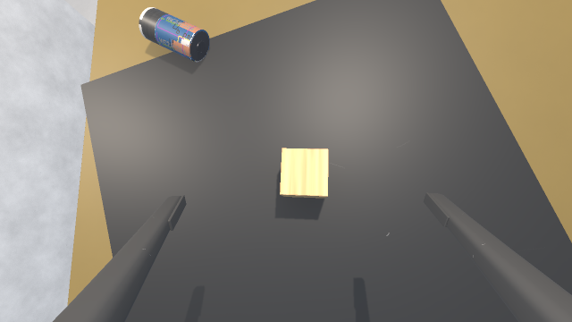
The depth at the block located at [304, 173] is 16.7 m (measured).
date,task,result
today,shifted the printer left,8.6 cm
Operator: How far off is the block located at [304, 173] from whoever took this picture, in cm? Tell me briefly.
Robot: Roughly 16.7 cm. The 16.7 m figure must have the wrong number or unit.
